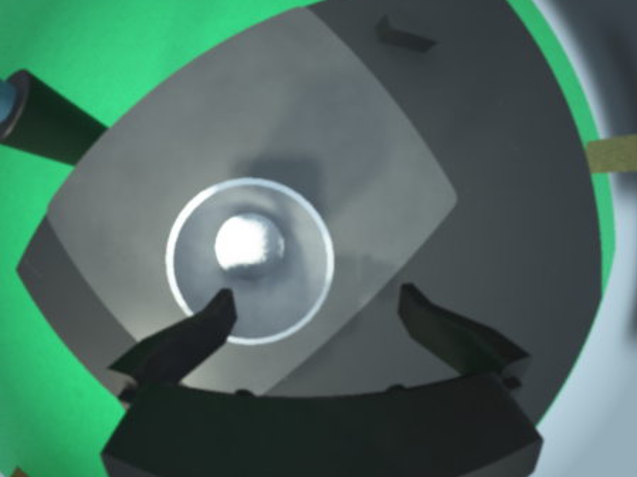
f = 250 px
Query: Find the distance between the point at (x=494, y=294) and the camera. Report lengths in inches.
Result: The scene depth at the point at (x=494, y=294) is 11.4 inches.
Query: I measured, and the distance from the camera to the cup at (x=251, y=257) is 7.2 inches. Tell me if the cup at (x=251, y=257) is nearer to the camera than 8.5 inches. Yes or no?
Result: yes
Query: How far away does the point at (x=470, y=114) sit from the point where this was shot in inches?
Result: In camera coordinates, the point at (x=470, y=114) has a depth of 9.3 inches.
